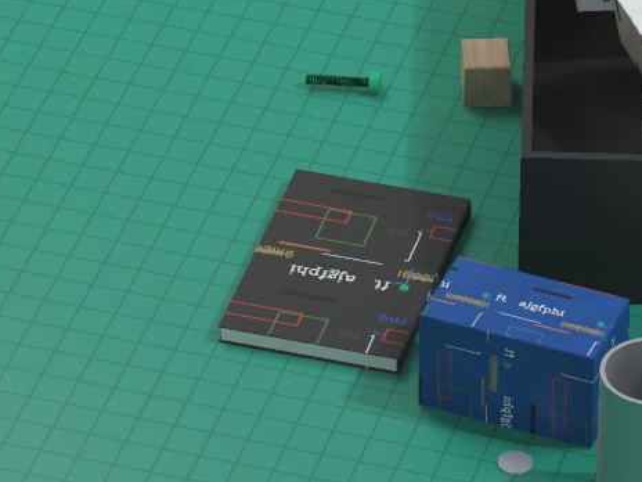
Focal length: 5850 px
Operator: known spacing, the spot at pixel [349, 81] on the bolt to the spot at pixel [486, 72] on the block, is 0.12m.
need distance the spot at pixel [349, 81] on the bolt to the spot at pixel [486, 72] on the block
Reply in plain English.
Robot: 0.12m, as you mentioned.
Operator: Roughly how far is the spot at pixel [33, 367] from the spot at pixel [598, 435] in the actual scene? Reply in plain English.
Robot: 0.48m
